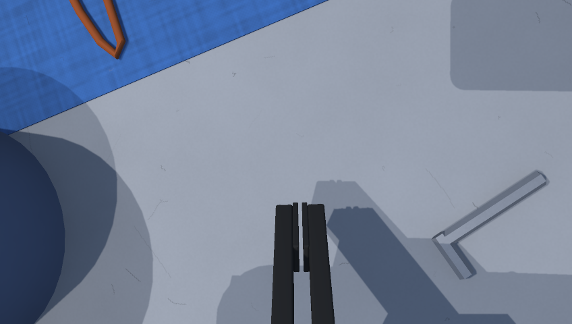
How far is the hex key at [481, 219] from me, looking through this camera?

The depth at the hex key at [481, 219] is 14.2 cm.

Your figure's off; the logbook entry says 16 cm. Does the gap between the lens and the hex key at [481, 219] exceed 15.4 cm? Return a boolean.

True

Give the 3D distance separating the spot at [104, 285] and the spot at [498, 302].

The vector from the spot at [104, 285] to the spot at [498, 302] has a length of 14.4 cm.

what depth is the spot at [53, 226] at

The camera is separated from the spot at [53, 226] by 18.3 cm.

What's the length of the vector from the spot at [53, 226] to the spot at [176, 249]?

The spot at [53, 226] and the spot at [176, 249] are 4.7 cm apart.

